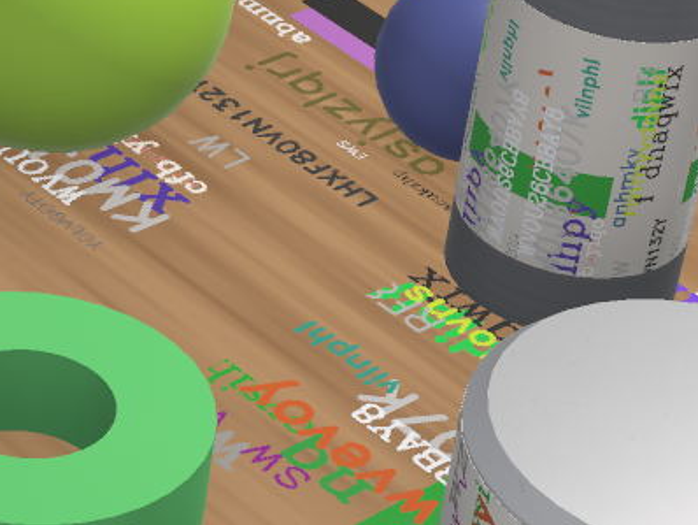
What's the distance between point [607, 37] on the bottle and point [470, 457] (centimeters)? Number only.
9.5
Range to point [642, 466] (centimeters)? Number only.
56.4
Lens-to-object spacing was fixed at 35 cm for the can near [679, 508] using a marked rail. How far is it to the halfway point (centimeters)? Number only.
17.5
